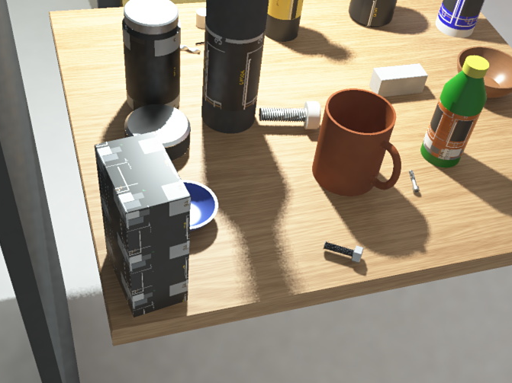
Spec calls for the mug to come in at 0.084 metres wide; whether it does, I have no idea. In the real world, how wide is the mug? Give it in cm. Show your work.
Depth ≈ 83.8 cm
Endpoints: (318, 135), (398, 152)
Size in the image = √((398 - 318)² + (152 - 135)²) = 82 px
Focal length ≈ 680 px
Physical size = depth × size in the image / focal length = 83.8 × 82 / 680 = 10.1 cm
